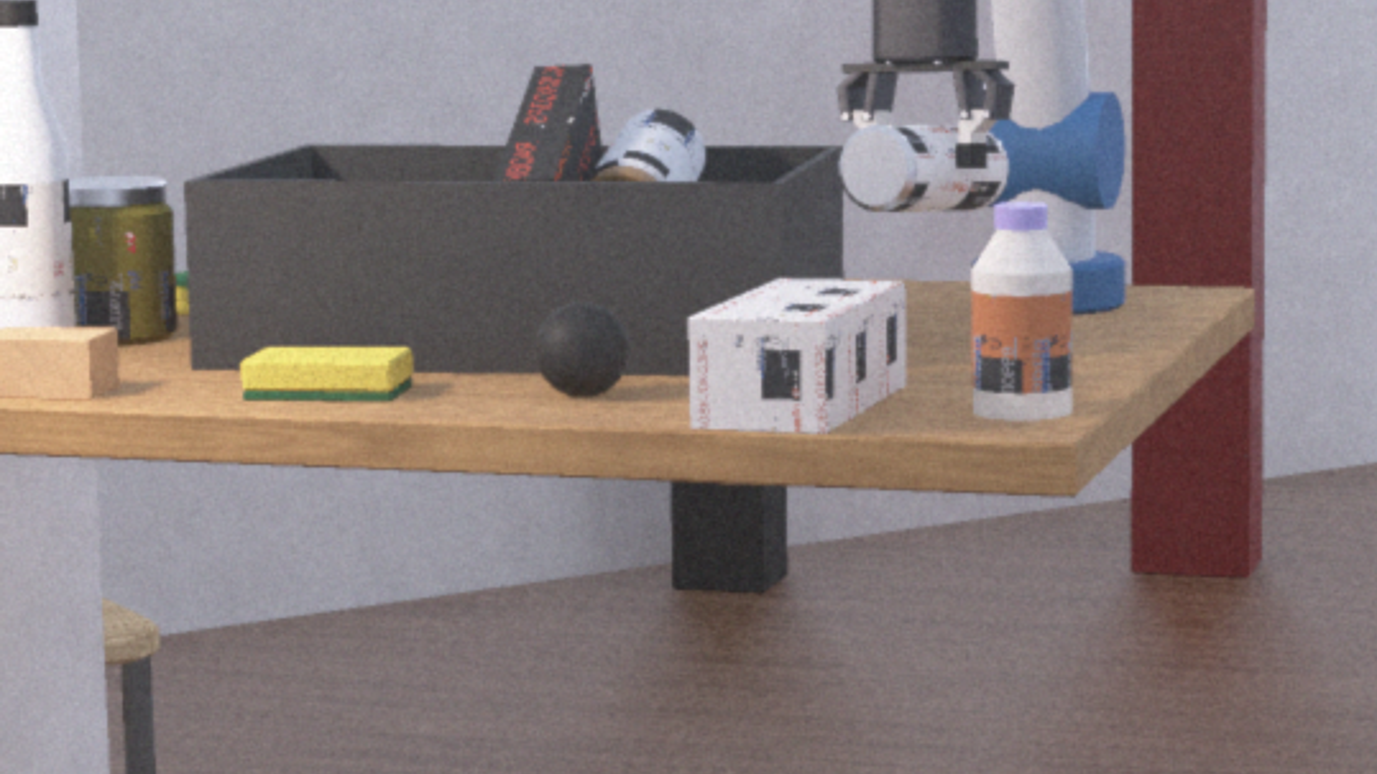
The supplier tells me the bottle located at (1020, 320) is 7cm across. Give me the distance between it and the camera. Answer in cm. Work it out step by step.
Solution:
Actual size = 7.0 cm, as given
Opposite edges: (974, 310), (1069, 310)
Size in the image = 1069 - 974 = 95 px
Focal length ≈ 3450 px
Distance from the camera = focal length * actual size / size in the image = 3450 * 7.0 / 95 = 254.2 cm
